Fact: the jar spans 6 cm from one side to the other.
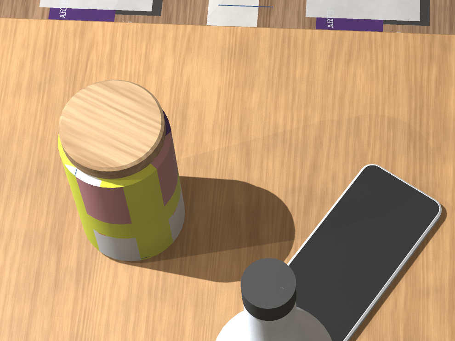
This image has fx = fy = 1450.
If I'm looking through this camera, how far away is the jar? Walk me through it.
Real size = 6.0 cm, as given
Edge pixels: (69, 183), (175, 157)
Apparent size = √((175 − 69)² + (183 − 157)²) = 109 px
Distance = focal length × real size / apparent size = 1450 × 6.0 / 109 = 79.8 cm
